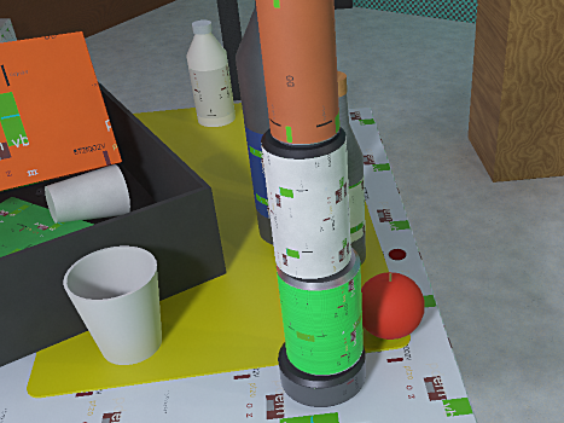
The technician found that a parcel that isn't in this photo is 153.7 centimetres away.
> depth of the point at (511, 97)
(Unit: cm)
Approximately 214.2cm.
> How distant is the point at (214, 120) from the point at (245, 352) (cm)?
Approximately 54.9cm.
